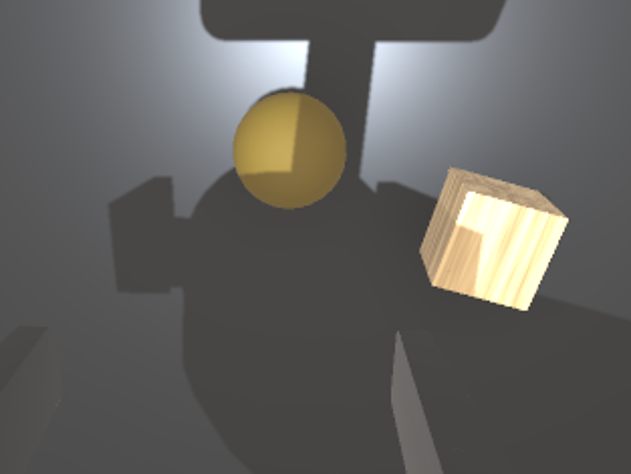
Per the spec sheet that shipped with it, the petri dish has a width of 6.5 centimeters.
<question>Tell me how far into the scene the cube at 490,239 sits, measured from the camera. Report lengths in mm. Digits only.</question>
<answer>248</answer>
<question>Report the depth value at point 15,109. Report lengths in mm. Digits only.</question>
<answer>274</answer>
